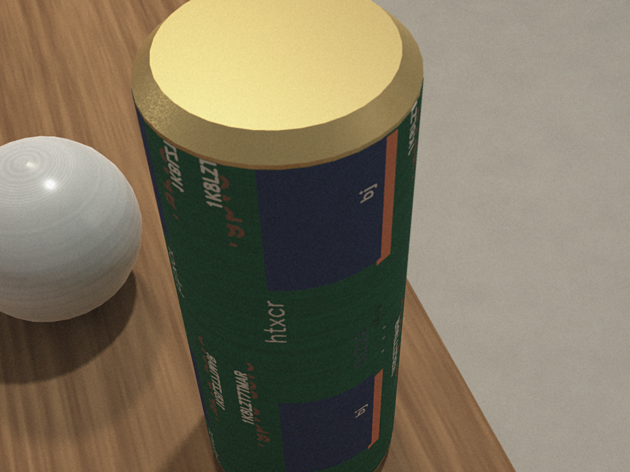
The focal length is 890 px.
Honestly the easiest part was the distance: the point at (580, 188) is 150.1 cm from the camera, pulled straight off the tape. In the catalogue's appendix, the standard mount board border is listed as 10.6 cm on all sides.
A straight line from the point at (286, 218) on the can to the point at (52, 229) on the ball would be 15 cm long.
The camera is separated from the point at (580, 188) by 150.1 cm.
